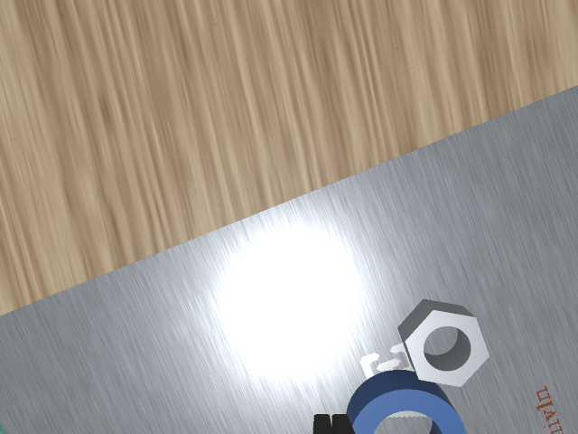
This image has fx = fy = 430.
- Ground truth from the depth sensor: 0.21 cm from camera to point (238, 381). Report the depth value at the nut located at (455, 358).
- 0.196 meters.
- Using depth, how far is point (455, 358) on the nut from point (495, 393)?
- That's roughly 0.032 meters.
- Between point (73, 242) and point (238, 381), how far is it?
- My estimate is 0.106 meters.
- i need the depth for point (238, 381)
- I think there's been a mix-up: it looks like 0.212 meters, not 0.21 cm.
